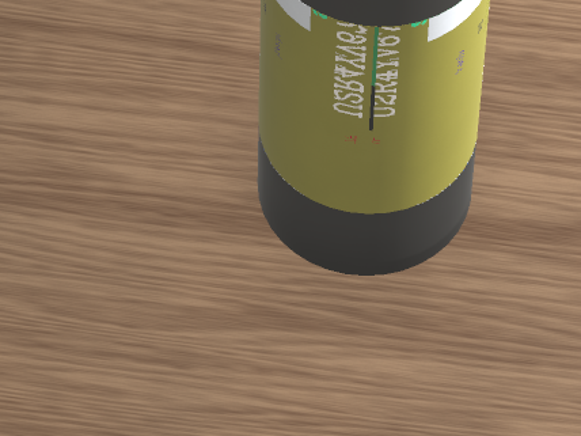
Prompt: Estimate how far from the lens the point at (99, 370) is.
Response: 1.51 meters

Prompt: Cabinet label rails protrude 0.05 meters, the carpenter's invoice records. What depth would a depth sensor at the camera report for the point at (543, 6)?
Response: 1.59 meters

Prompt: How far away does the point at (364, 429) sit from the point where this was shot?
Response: 1.5 meters

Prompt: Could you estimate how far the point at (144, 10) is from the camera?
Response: 1.59 meters

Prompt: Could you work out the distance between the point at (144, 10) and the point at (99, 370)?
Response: 0.15 meters

